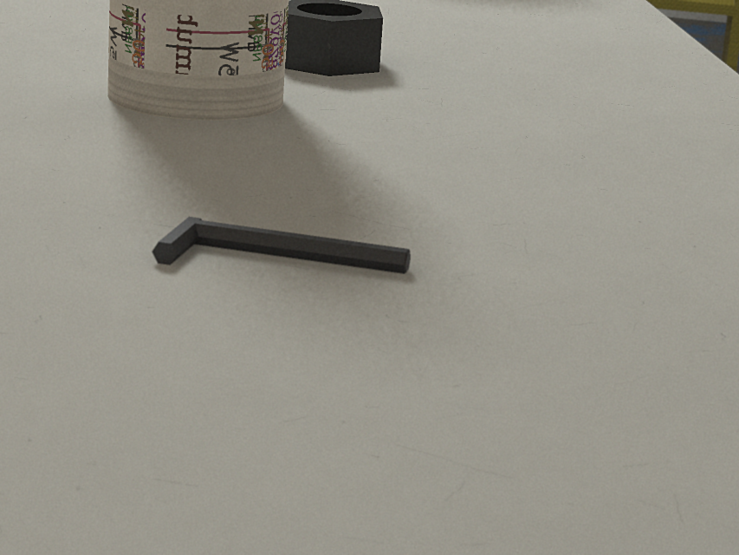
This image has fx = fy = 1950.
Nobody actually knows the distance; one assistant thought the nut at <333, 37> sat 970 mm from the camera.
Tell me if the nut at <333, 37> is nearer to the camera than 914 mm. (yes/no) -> yes
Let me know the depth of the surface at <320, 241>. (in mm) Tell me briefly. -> Roughly 504 mm.
